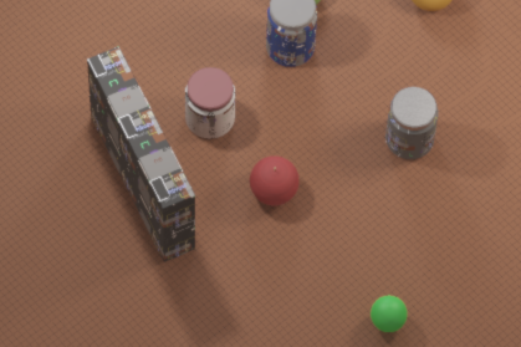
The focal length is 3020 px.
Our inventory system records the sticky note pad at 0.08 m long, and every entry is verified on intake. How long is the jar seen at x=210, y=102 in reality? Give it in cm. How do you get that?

Distance from the camera ≈ 481.4 cm
Endpoints: (210, 67), (210, 137)
Span in the image = 137 - 67 = 70 px
True span = distance from the camera × span in the image / focal length = 481.4 × 70 / 3020 = 11.2 cm
